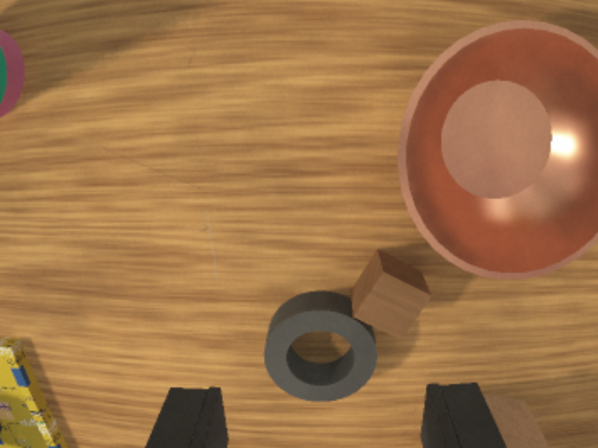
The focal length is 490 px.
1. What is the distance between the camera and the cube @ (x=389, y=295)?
Somewhere near 20.1 centimeters.
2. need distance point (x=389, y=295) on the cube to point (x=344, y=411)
About 9.2 centimeters.
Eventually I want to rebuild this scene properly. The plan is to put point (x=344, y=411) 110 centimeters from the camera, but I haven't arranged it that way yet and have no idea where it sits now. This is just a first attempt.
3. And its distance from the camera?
About 25.4 centimeters from the camera.
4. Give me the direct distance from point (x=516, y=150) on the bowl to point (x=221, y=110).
About 13 centimeters apart.
